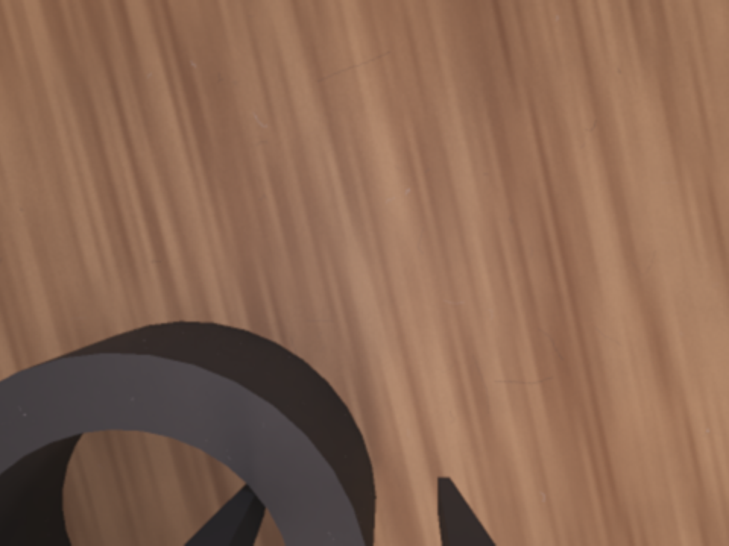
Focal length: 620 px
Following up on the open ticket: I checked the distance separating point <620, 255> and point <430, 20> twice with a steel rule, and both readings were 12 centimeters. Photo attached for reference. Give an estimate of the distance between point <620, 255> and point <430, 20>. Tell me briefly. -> Straight line: 12 centimeters.
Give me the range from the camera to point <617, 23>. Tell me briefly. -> That's 24 centimeters.
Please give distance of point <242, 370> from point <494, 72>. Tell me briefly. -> Straight line: 15 centimeters.
